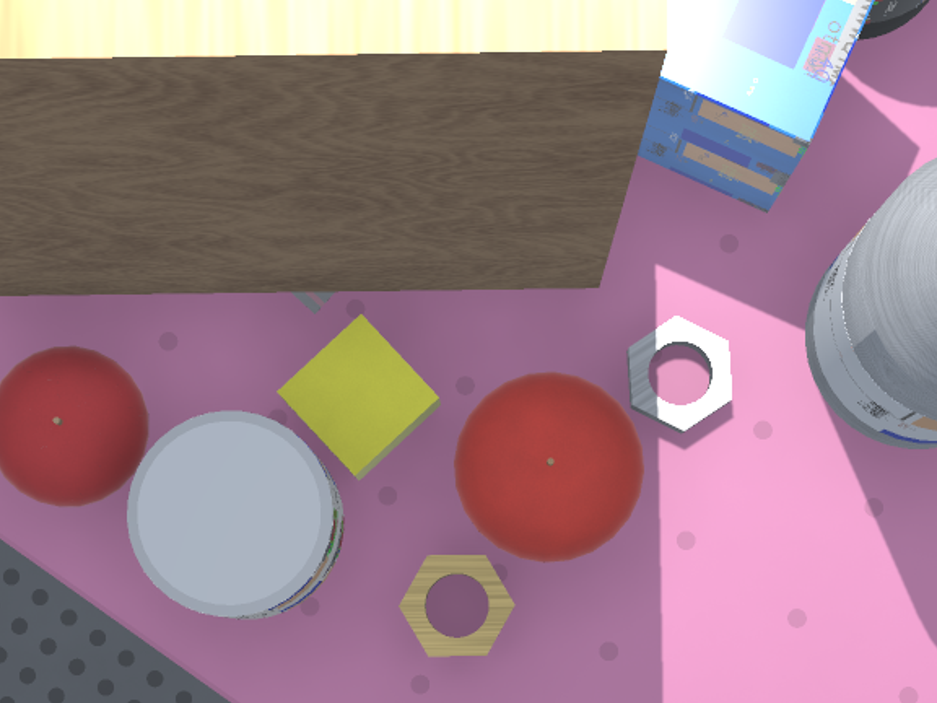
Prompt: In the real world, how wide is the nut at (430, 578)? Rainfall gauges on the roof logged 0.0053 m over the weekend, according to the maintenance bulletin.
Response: ~0.04 m.

